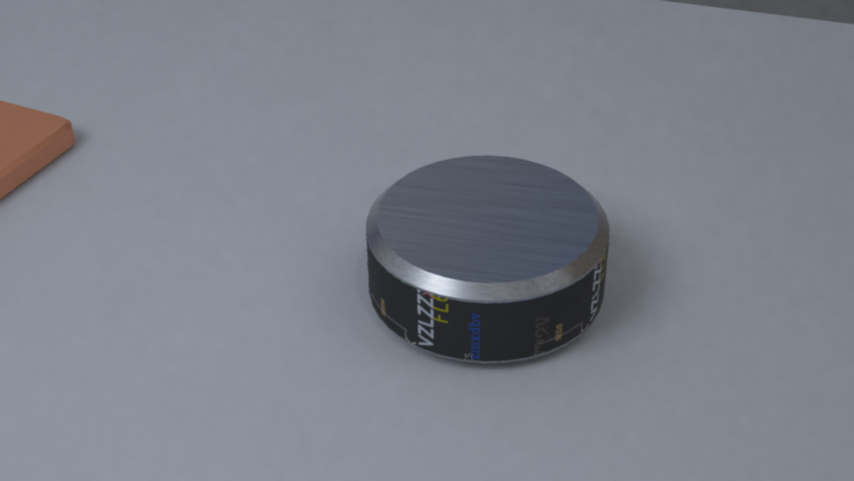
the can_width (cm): 8
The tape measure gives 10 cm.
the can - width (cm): 10
